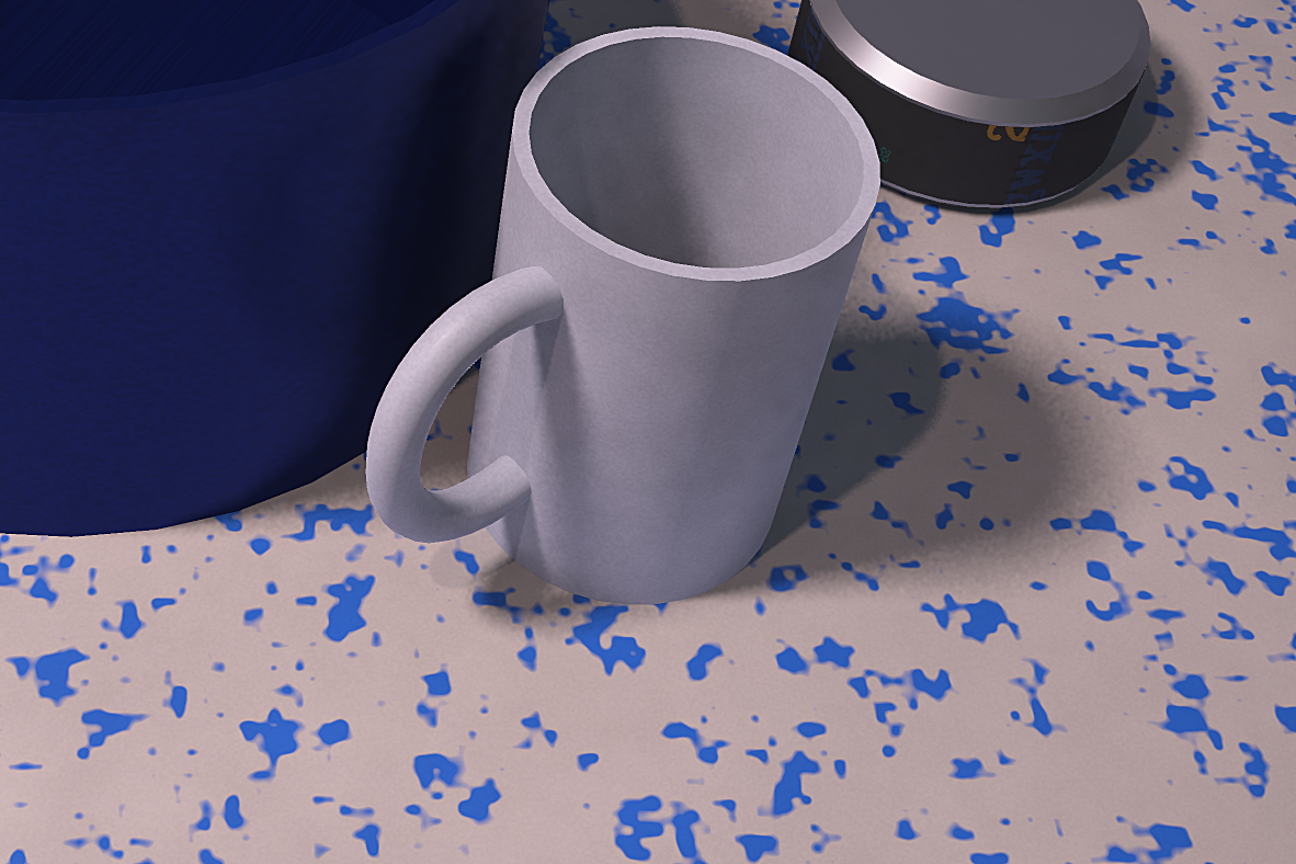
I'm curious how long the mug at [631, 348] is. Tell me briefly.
close to 0.113 m
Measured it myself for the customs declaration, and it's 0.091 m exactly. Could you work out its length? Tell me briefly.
0.091 m.
